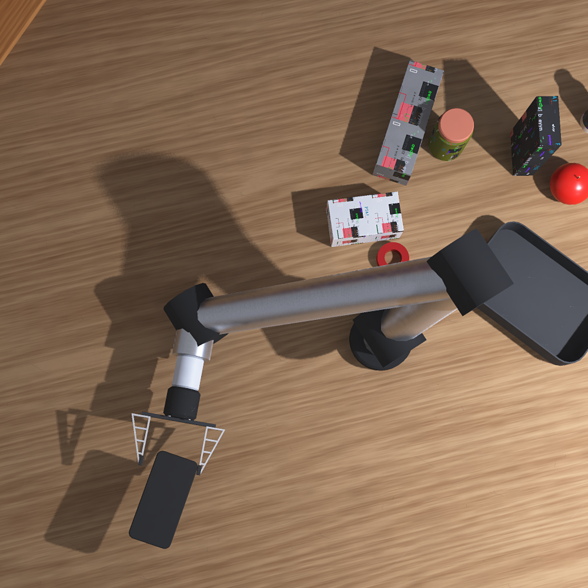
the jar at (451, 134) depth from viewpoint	5 ft
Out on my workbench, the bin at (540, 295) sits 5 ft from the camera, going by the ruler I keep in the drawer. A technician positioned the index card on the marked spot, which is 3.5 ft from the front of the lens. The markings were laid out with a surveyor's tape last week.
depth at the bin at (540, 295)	5 ft
